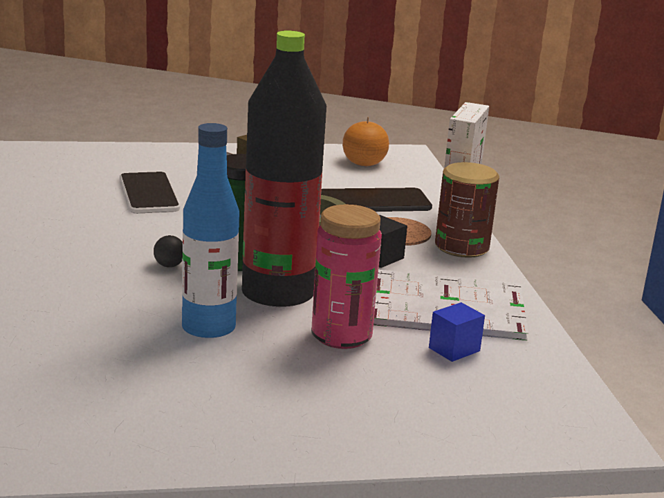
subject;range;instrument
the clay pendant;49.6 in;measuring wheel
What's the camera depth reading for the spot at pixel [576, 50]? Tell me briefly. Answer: The distance between the lens and the spot at pixel [576, 50] is 174.4 in.
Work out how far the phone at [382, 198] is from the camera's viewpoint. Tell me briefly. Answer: Along the camera's viewing axis, the phone at [382, 198] is 61.9 in out.
